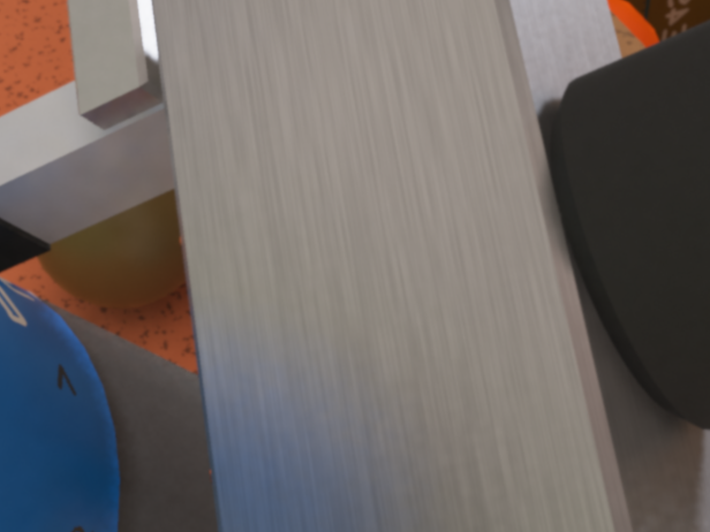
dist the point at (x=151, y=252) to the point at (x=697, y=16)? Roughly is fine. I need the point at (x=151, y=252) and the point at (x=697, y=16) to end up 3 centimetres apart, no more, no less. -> about 24 centimetres
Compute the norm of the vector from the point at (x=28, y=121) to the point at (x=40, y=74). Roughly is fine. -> about 40 centimetres
